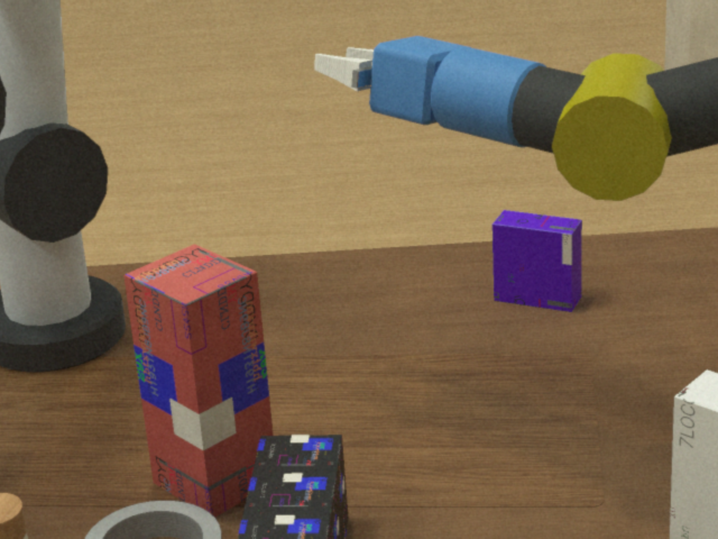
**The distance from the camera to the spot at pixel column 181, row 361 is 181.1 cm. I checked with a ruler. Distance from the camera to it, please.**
181.1 cm

